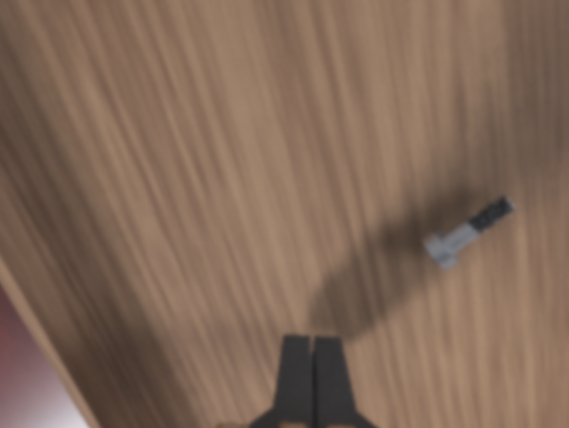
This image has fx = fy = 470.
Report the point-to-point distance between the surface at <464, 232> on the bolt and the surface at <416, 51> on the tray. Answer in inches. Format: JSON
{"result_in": 1.8}
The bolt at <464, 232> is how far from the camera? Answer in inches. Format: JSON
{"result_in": 4.7}
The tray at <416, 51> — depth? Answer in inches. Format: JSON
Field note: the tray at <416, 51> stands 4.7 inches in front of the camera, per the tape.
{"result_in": 4.7}
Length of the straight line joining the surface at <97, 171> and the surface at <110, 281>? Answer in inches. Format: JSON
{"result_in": 1.6}
